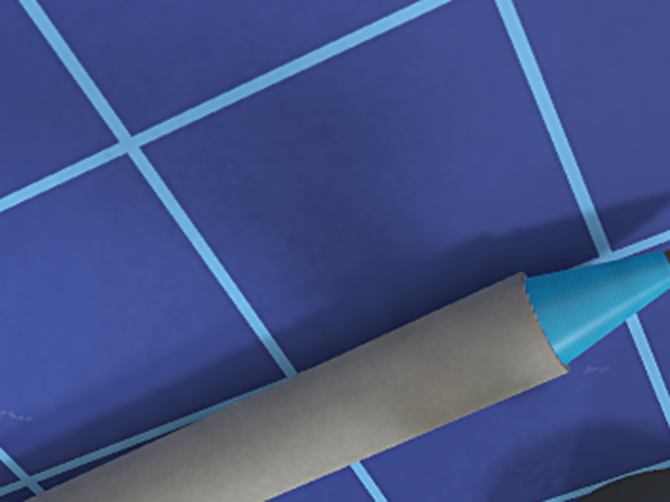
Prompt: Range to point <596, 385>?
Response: 5.9 inches

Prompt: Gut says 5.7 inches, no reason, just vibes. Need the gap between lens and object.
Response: 5.9 inches

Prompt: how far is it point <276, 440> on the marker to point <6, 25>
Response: 2.2 inches

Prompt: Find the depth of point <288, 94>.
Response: 4.6 inches

